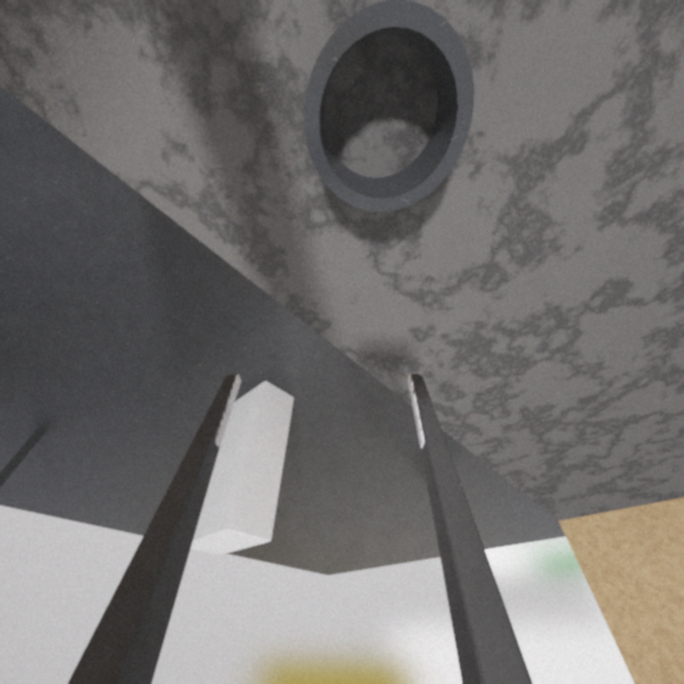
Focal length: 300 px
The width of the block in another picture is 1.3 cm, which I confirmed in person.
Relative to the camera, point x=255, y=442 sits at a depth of 127 cm.
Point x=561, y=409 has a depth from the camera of 43 cm.
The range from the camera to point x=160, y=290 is 113 cm.
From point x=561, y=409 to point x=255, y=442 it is 114 cm.
